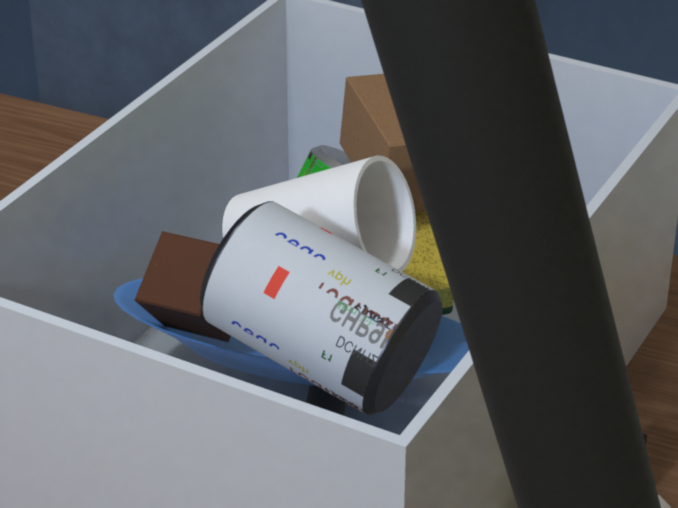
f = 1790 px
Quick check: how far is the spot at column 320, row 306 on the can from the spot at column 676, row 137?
32.4 cm

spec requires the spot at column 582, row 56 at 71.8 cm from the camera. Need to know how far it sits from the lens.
325 cm

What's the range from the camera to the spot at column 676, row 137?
112.4 cm

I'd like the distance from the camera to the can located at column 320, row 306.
90.9 cm

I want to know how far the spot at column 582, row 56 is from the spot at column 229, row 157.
210.2 cm

